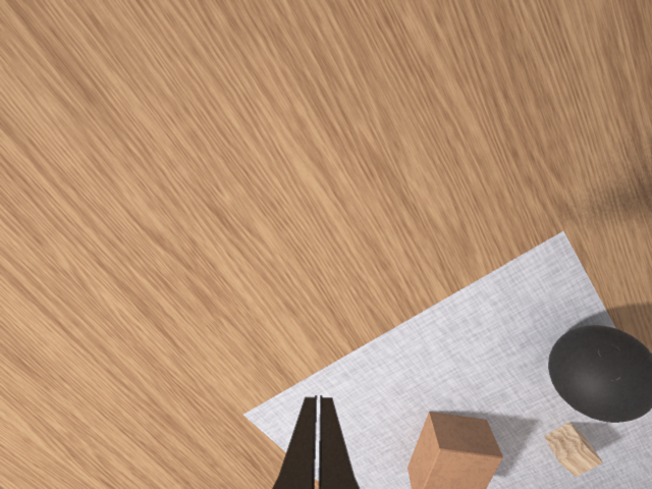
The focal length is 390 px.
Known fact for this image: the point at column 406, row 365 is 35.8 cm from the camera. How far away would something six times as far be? 214.8 cm
